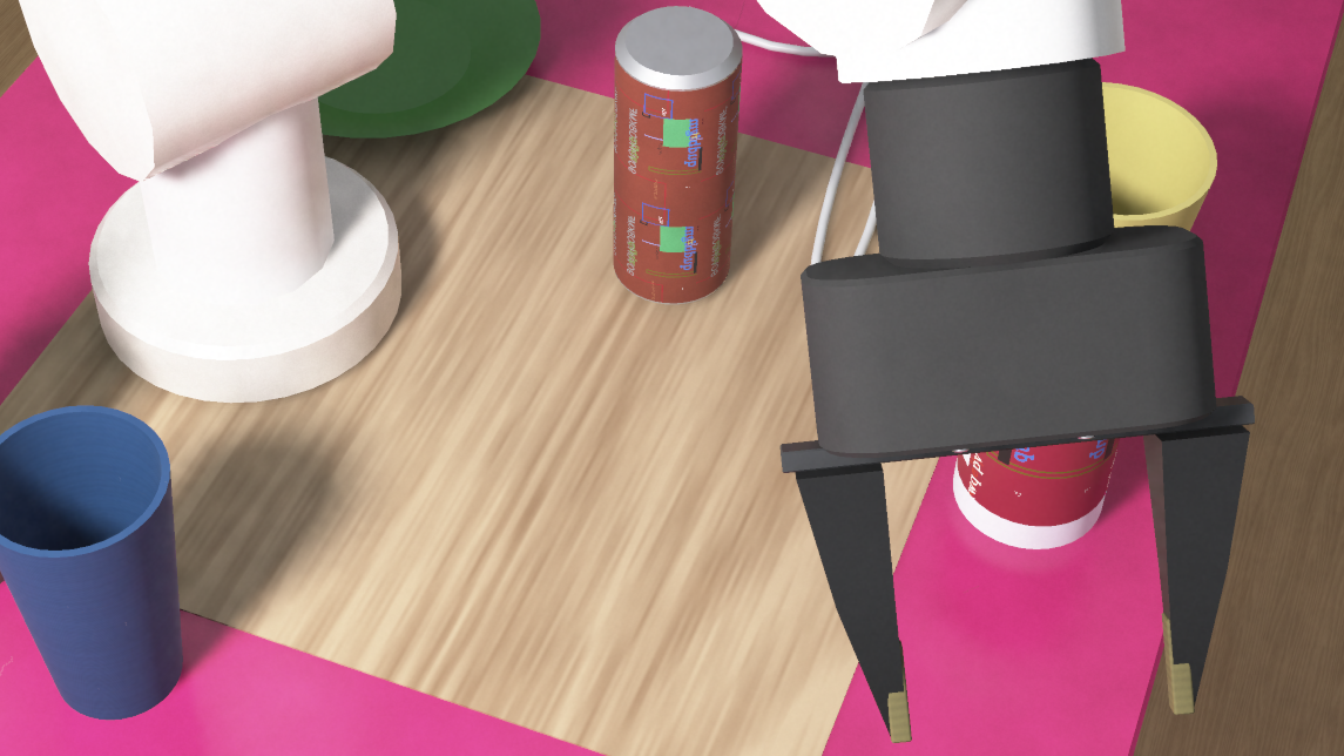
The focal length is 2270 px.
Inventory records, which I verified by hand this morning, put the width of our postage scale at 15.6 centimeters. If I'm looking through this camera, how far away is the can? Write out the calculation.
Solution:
Real size ~ 5.1 cm
Edges: (614, 154), (735, 156)
Size in pixels = sqrt((735 - 614)**2 + (156 - 154)**2) = 121 px
Depth = focal length * real size / size in pixels = 2270 * 5.1 / 121 = 95.7 cm
